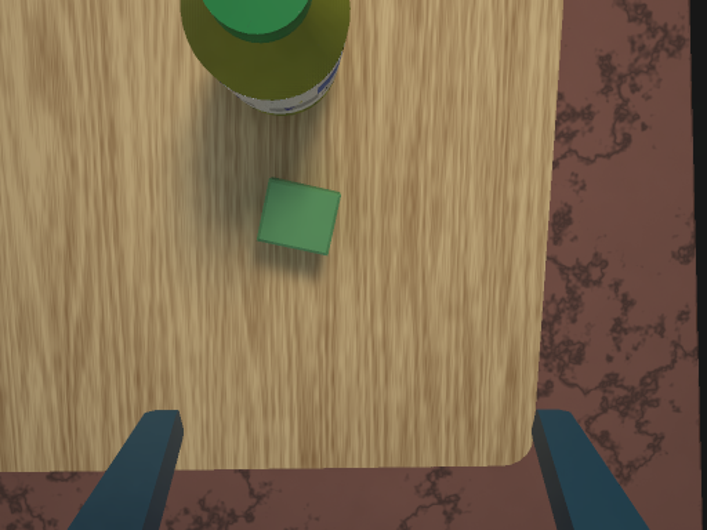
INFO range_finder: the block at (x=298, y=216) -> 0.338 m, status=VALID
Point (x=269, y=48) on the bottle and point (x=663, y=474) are 0.367 m apart.
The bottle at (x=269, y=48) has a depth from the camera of 0.222 m.
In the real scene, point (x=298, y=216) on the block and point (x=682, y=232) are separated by 0.235 m, point to point.
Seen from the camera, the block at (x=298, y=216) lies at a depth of 0.338 m.
